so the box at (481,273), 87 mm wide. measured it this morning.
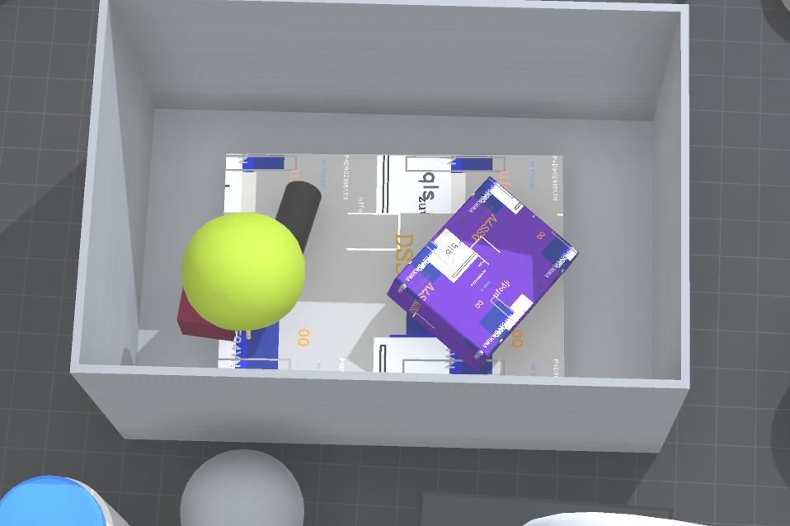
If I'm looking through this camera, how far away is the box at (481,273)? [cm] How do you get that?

Real size = 8.7 cm (from the question)
Endpoints: (430, 331), (533, 214)
Size in pixels = sqrt((533 - 430)**2 + (331 - 214)**2) = 156 px
Focal length ~ 2110 px
Distance = focal length * real size / size in pixels = 2110 * 8.7 / 156 = 117.7 cm
